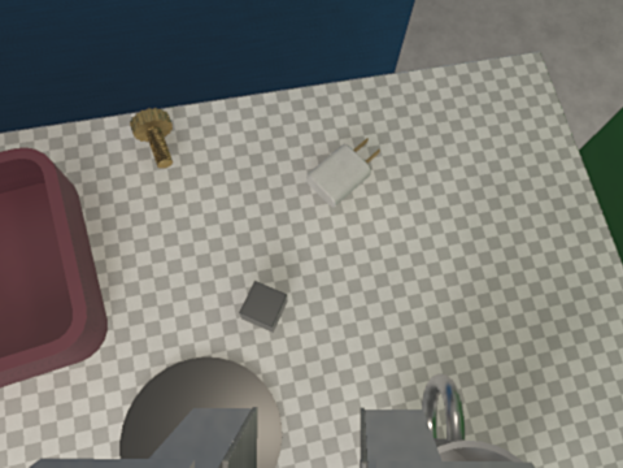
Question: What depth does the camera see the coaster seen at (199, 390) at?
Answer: Around 15.3 inches.

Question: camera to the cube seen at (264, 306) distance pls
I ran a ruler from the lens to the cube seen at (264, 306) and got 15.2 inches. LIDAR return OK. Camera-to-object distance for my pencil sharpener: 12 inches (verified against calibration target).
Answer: 15.2 inches.

